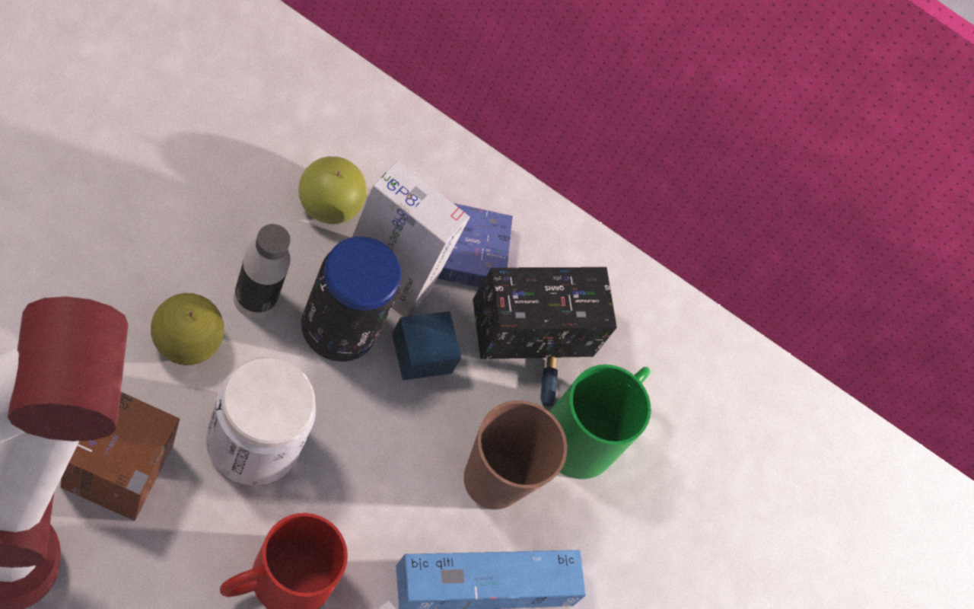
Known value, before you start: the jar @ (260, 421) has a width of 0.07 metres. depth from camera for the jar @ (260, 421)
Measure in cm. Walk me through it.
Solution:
True span ≈ 7.0 cm (as stated)
Edges: (214, 405), (307, 436)
Span in pixels = √((307 - 214)² + (436 - 405)²) = 98 px
Focal length ≈ 1680 px
Distance = focal length × true span / span in pixels = 1680 × 7.0 / 98 = 120.0 cm
